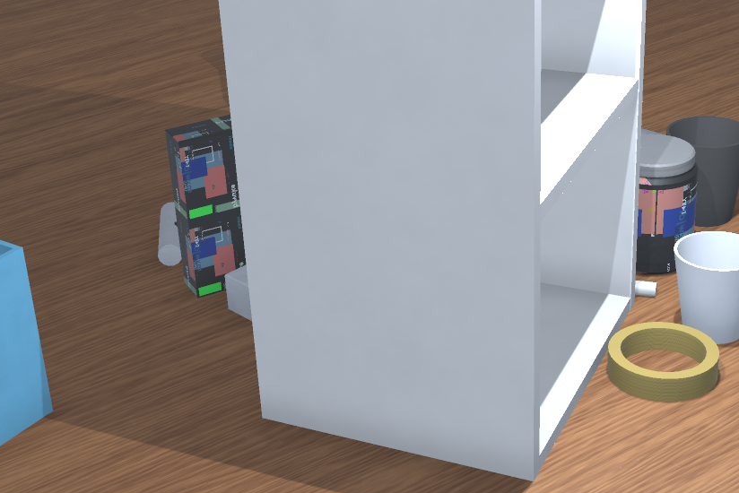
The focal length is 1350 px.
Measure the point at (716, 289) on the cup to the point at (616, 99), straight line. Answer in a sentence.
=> A string stretched from the point at (716, 289) on the cup to the point at (616, 99) would measure 204 mm.
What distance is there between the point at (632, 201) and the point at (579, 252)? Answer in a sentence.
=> From the point at (632, 201) to the point at (579, 252) it is 81 mm.
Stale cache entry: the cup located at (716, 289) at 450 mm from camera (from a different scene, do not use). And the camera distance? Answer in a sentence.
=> In camera coordinates, the cup located at (716, 289) has a depth of 1252 mm.
